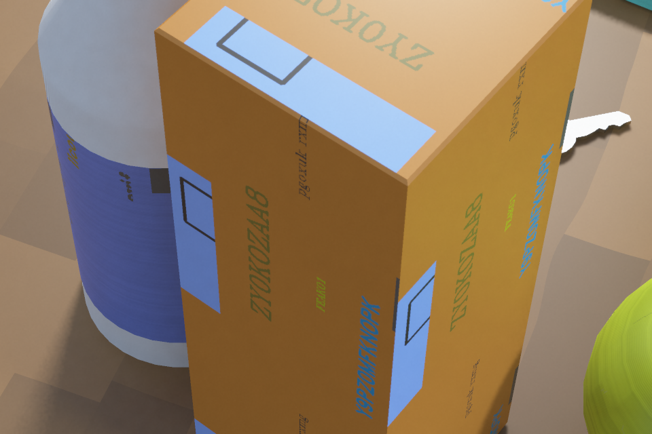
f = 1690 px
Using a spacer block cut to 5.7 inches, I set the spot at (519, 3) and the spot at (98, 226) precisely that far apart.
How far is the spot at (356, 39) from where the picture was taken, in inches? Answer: That's 12.1 inches.
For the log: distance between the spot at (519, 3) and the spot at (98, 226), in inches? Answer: You said it's 5.7 inches.
